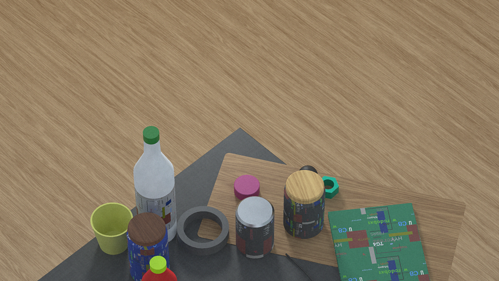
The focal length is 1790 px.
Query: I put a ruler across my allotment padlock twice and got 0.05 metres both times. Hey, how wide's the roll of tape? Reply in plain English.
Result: In reality, the roll of tape is 0.1 metres wide.
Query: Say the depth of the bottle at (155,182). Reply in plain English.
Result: The camera sees the bottle at (155,182) at a depth of 3.33 metres.
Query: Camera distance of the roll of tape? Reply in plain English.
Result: The roll of tape has a depth from the camera of 3.44 metres.
